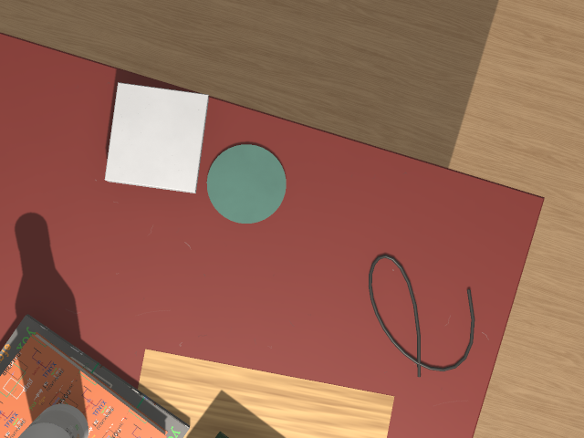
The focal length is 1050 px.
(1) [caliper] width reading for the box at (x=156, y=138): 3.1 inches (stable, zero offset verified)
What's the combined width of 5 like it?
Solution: That would be 15.5 inches.
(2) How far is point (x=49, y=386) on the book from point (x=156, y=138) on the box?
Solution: Straight line: 9.2 inches.
